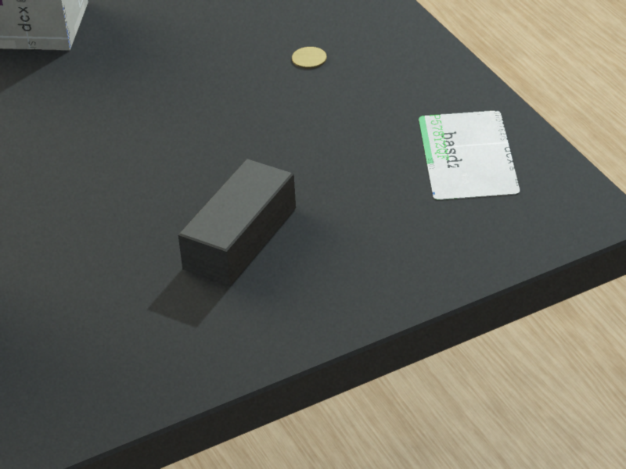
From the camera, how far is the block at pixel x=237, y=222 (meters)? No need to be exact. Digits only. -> 0.97
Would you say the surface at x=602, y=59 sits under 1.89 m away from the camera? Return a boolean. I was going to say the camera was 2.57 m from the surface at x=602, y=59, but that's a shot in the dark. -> False
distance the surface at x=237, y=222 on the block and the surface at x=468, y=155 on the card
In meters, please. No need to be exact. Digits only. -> 0.17
